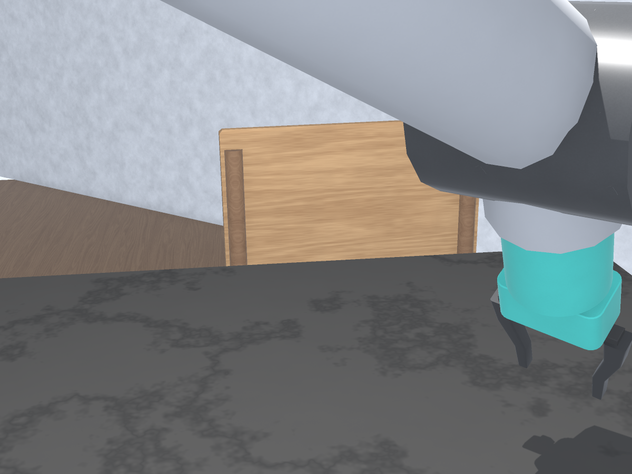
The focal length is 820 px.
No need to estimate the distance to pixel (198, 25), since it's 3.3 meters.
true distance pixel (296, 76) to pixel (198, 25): 0.52 meters
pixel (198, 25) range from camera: 3.3 meters
